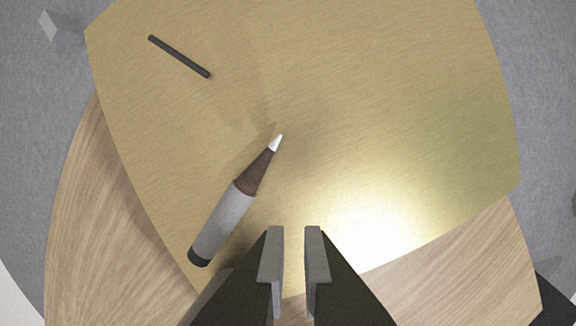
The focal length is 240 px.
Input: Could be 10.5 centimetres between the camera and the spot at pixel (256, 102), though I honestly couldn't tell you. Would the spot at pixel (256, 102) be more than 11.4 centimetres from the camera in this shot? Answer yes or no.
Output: yes
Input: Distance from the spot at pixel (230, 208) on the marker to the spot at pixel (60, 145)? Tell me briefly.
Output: ~172.7 centimetres
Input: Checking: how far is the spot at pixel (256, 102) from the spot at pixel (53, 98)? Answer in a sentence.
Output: That's roughly 180.4 centimetres.
